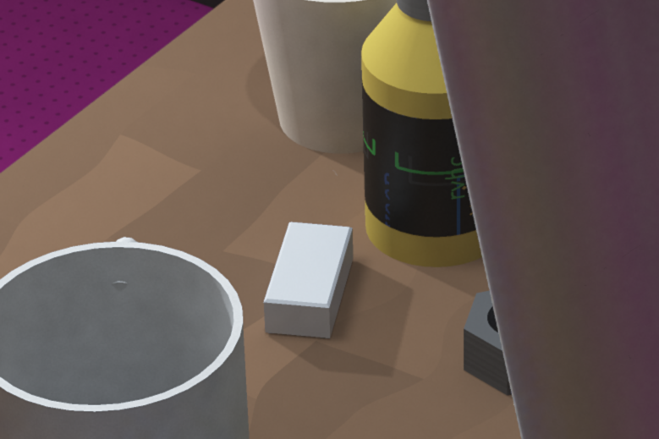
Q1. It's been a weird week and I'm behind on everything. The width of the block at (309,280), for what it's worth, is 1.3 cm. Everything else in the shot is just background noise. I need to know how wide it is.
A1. 1.3 cm

